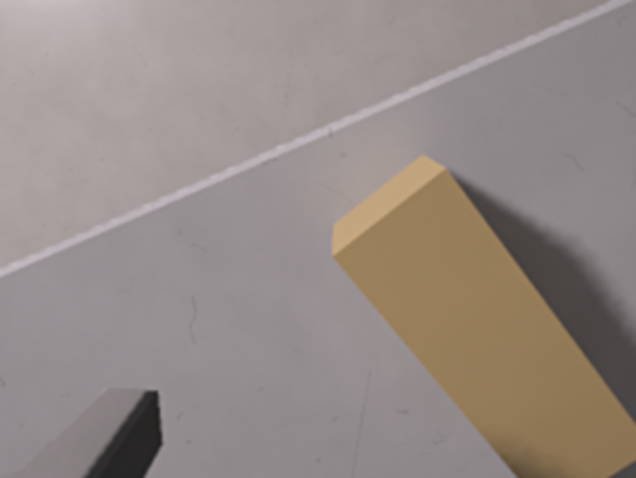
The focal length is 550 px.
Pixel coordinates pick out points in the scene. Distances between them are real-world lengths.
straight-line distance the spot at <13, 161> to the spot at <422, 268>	80.4 cm
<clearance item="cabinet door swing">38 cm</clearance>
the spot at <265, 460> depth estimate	22.1 cm
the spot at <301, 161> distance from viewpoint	19.3 cm
